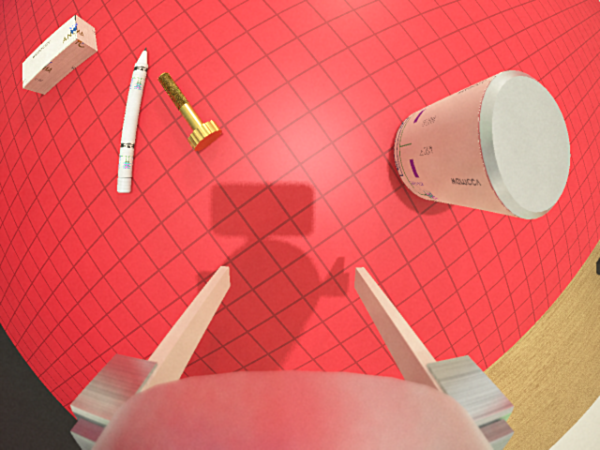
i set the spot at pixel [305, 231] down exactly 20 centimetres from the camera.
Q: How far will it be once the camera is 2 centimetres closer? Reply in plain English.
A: It works out to 18 centimetres.
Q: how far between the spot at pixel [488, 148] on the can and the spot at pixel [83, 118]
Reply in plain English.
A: Straight line: 28.7 centimetres.
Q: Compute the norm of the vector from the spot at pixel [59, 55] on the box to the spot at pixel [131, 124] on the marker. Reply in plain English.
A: 10.8 centimetres
